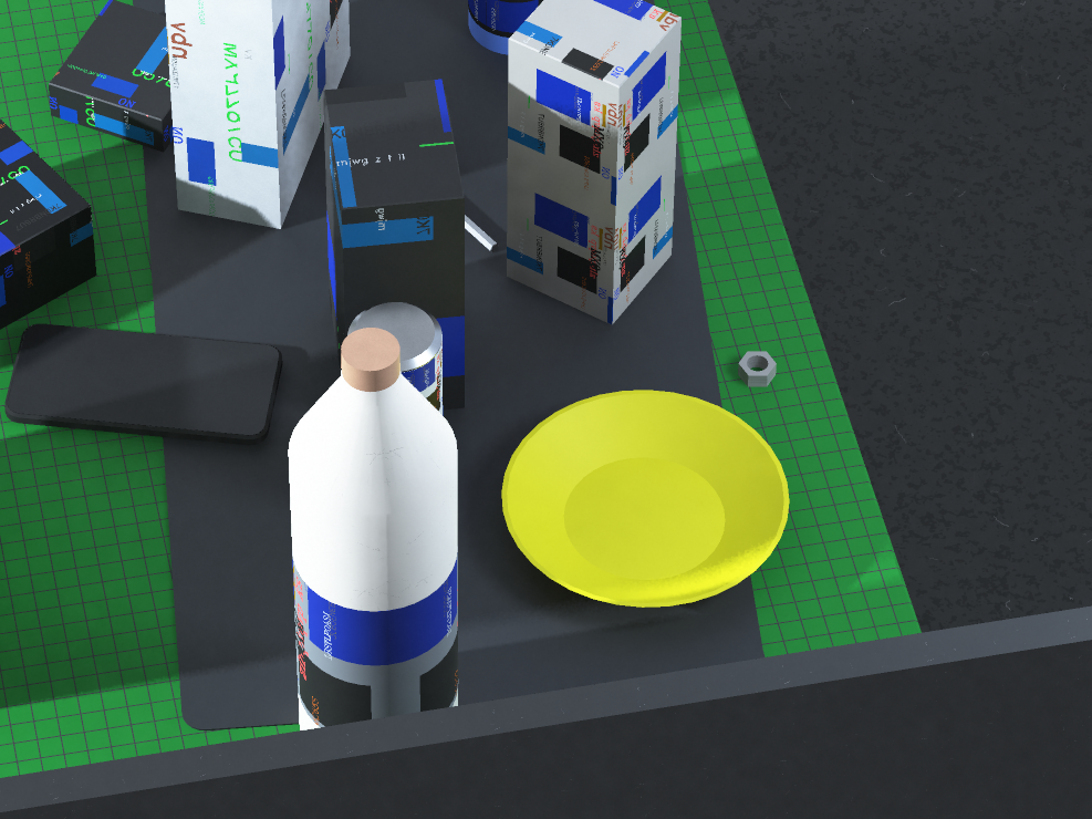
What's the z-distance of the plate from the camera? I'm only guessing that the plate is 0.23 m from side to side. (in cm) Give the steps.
Physical size ≈ 16.3 cm
Endpoints: (503, 484), (787, 512)
Size in the image = sqrt((787 - 503)^2 + (512 - 484)^2) = 285 px
Focal length ≈ 5060 px
Depth = focal length * physical size / size in the image = 5060 * 16.3 / 285 = 289.4 cm
